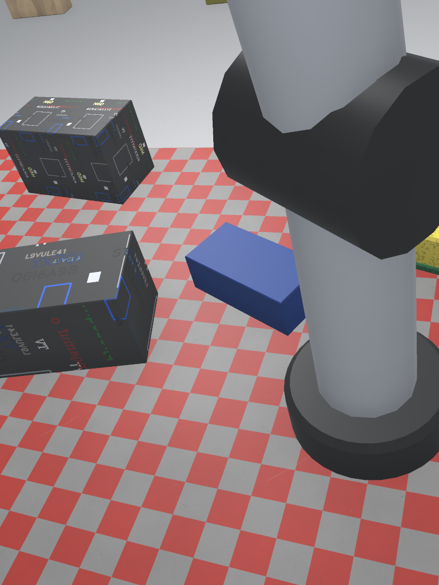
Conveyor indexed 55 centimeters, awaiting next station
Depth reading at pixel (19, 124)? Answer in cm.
Depth: 60.3 centimeters.
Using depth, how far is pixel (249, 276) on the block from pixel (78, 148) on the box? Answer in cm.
I get 22.8 centimeters.
